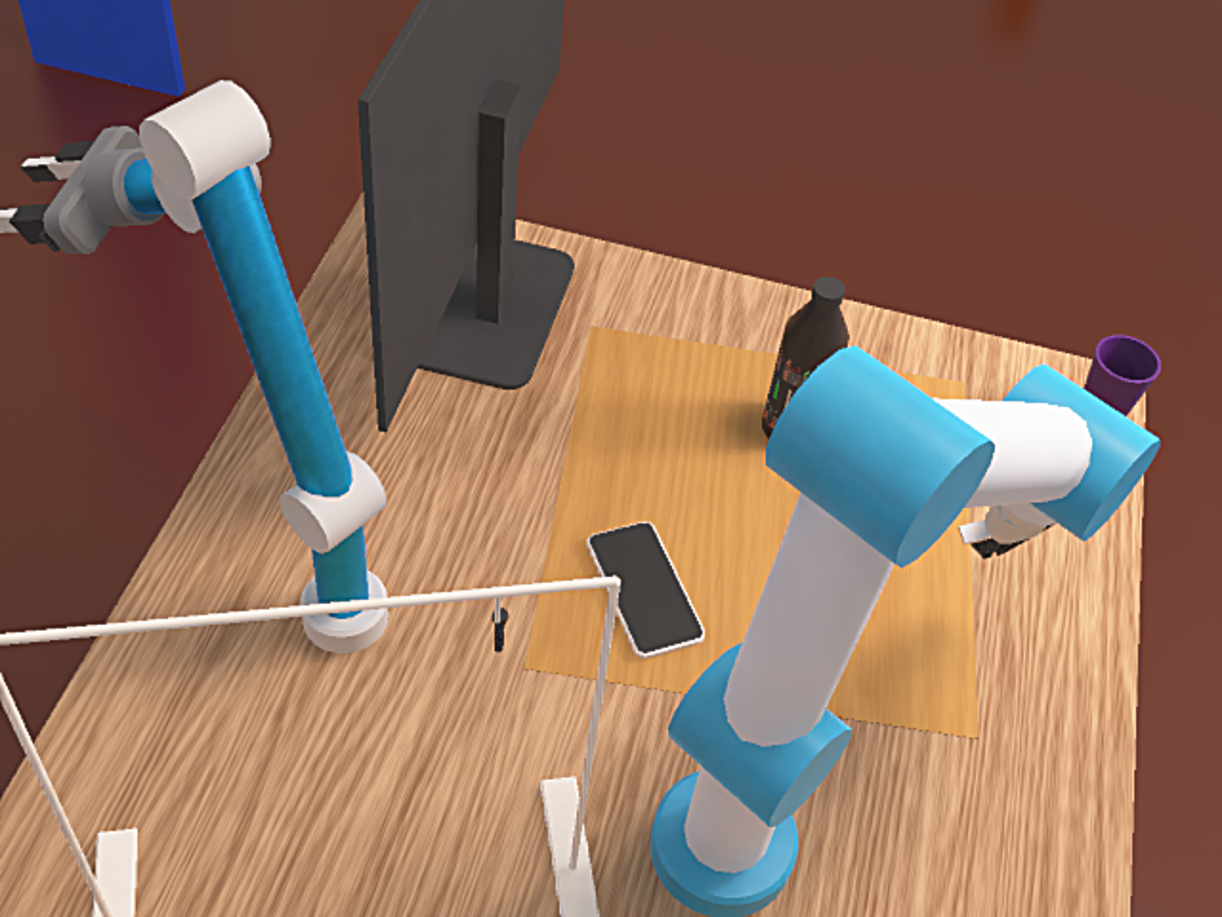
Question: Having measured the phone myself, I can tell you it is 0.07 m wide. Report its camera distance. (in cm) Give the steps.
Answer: True span: about 7.0 cm (your figure)
Endpoints: (617, 602), (677, 573)
Span in the image = sqrt((677 - 617)^2 + (602 - 573)^2) = 67 px
Focal length: about 1440 px
Depth = focal length * true span / span in the image = 1440 * 7.0 / 67 = 150.4 cm
